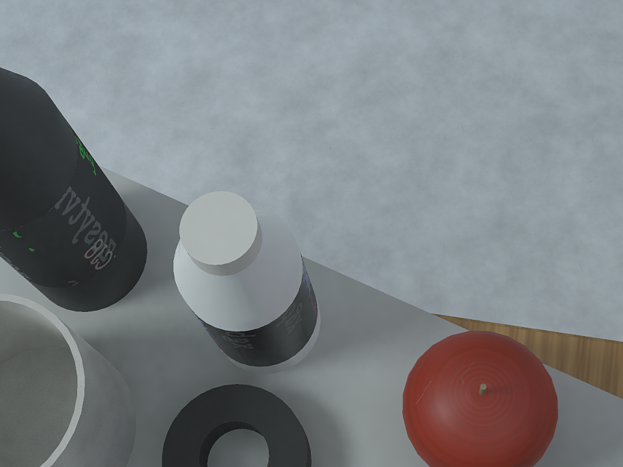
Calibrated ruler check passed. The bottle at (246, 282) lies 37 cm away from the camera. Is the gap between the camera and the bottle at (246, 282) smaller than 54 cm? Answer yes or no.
Yes
